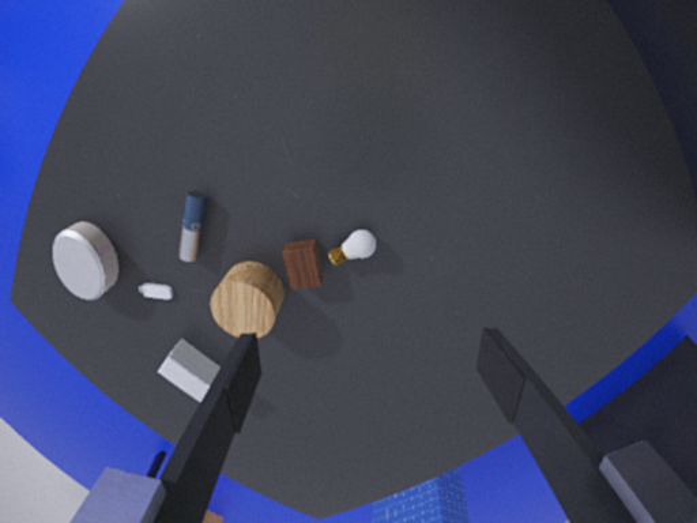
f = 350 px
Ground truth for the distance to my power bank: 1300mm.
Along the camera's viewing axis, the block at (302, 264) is 297mm out.
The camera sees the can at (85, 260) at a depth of 291mm.
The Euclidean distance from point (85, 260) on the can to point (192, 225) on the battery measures 141mm.
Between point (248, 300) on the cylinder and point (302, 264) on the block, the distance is 57mm.
